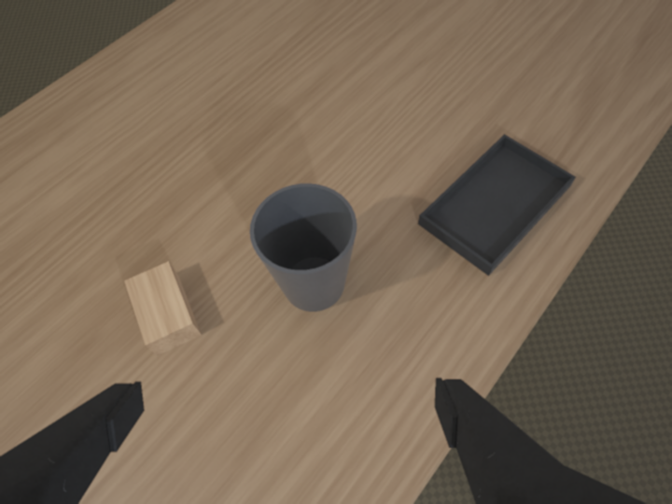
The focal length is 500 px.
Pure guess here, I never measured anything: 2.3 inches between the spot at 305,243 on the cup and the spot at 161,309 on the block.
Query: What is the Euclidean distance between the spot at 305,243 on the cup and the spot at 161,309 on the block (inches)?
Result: About 5.1 inches.
